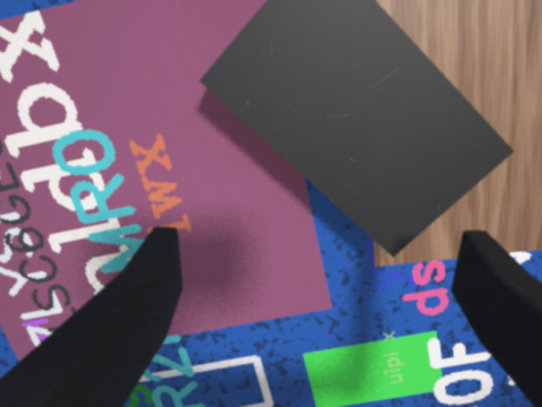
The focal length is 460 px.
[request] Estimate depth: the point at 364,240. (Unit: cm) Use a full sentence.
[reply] The camera is separated from the point at 364,240 by 19.3 cm.
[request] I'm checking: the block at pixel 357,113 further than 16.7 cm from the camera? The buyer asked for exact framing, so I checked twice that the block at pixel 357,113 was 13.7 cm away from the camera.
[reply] No
